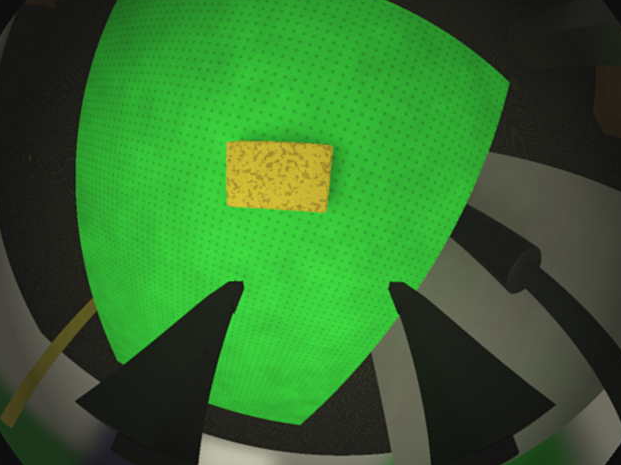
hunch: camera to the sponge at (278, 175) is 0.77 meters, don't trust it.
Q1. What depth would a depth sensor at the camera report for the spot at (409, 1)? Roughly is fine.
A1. 0.61 meters

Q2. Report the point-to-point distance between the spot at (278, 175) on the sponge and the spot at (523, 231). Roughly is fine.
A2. 0.53 meters

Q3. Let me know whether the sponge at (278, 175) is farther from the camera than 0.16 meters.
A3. yes

